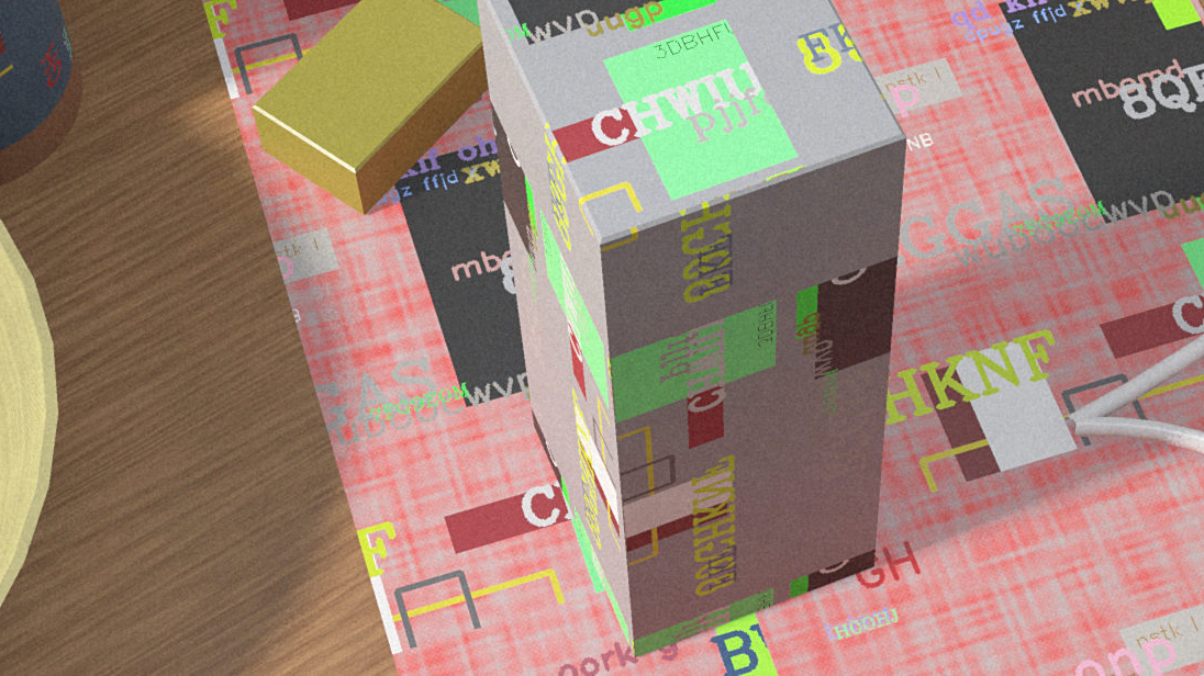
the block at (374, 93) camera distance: 79 cm
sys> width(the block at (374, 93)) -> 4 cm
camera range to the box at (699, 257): 53 cm
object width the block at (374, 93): 4 cm
